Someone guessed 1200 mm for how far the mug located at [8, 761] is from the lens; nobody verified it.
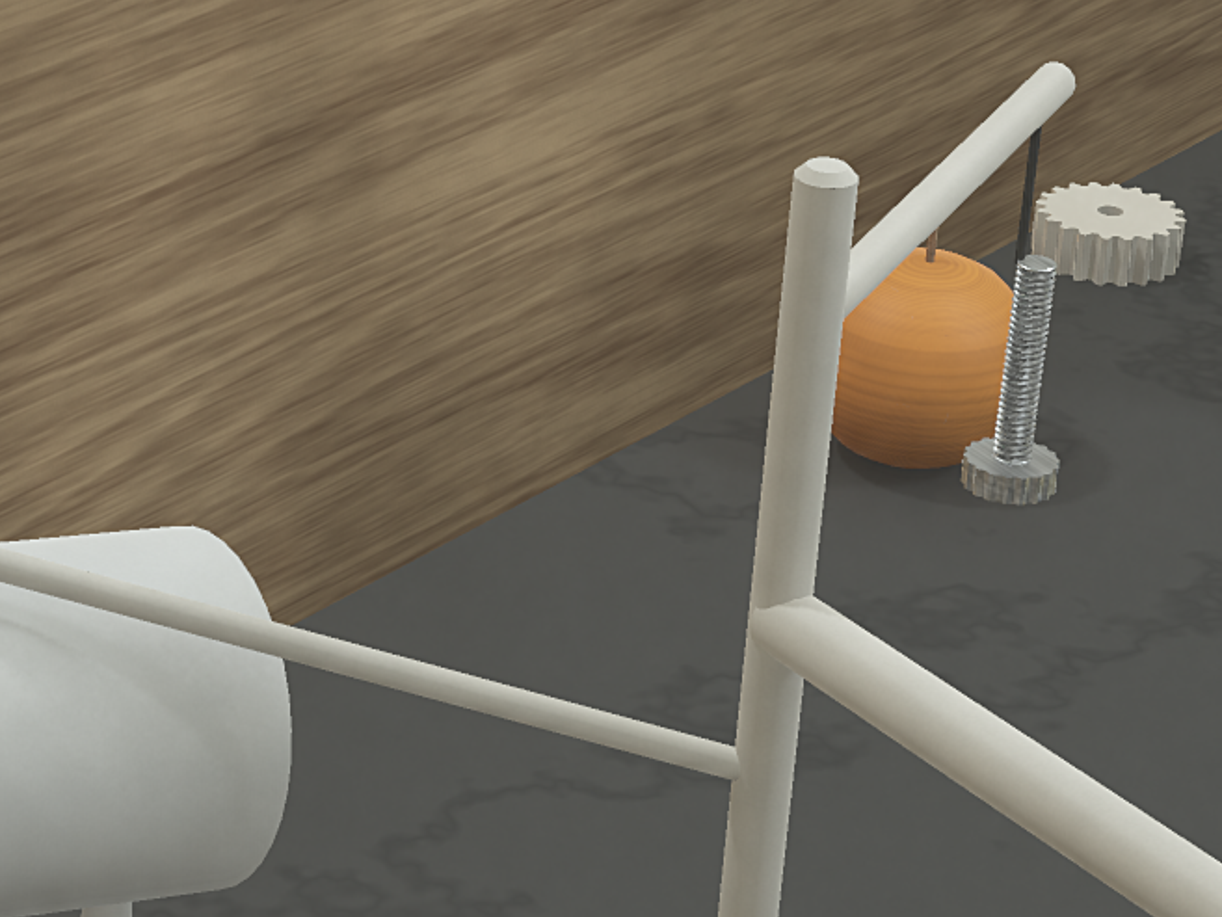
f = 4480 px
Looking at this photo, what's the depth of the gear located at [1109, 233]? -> roughly 1384 mm
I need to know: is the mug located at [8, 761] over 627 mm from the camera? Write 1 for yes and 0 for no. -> 1
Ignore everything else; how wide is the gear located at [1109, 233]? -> roughly 45 mm
